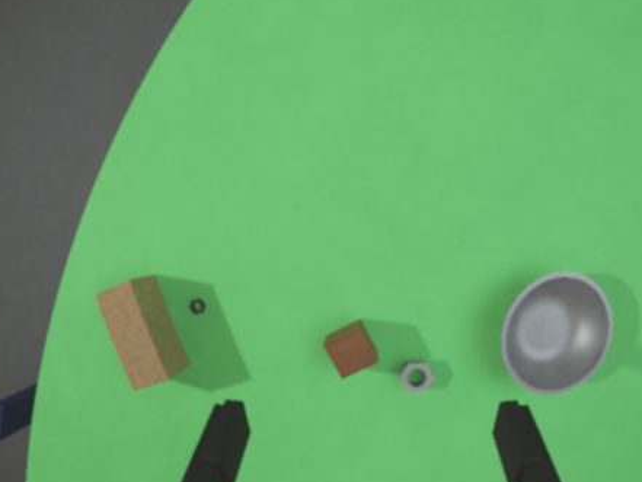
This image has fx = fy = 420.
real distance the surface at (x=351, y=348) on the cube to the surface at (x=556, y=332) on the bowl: 14 cm.
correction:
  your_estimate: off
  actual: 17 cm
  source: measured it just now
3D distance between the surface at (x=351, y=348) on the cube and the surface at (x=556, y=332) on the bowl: 17 cm.
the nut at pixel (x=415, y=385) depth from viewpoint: 31 cm.
